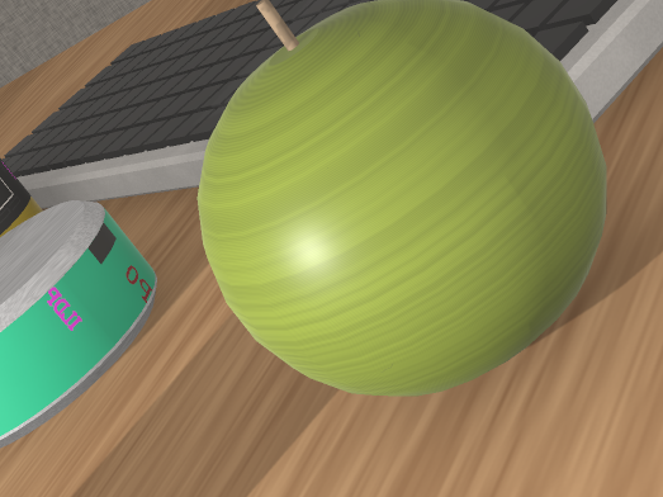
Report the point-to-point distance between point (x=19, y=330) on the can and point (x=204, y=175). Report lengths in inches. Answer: 5.7
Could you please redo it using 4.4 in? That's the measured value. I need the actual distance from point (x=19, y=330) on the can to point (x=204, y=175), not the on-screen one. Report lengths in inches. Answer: 4.4
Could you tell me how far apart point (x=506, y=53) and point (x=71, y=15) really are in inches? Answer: 105.2
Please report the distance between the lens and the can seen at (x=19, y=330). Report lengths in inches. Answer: 11.9
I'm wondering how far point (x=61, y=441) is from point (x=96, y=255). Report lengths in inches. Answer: 1.7
